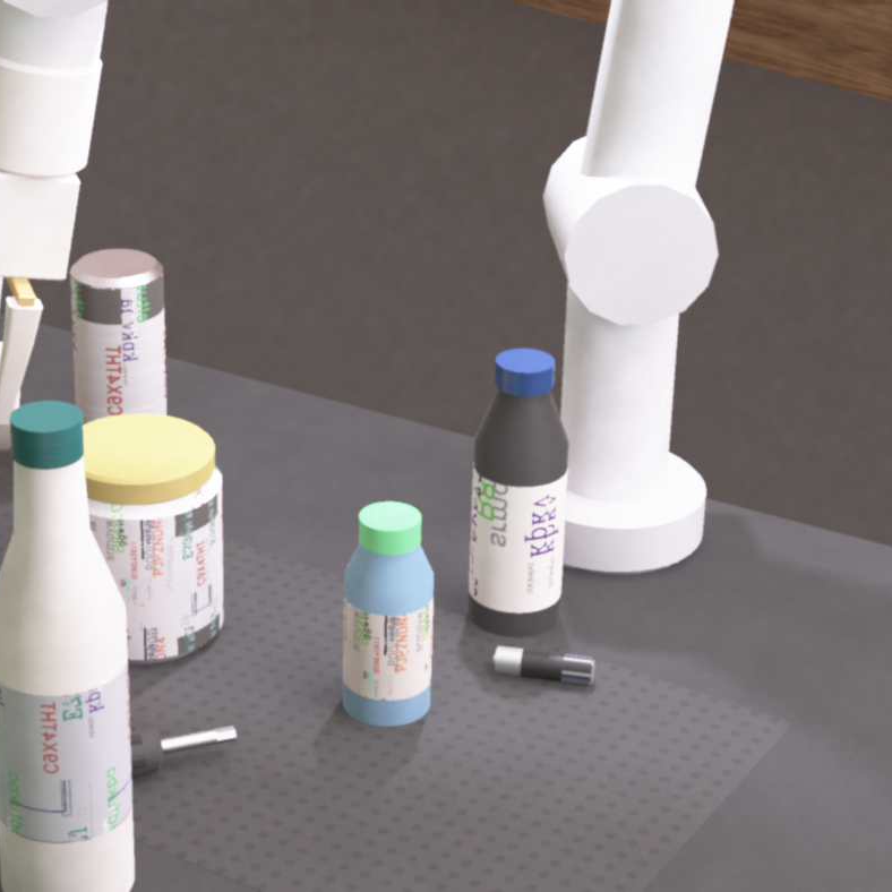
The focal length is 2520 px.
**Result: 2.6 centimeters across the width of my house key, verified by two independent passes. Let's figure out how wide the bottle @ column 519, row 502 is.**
Approximately 5 centimeters.

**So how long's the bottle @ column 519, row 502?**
My estimate is 15 centimeters.

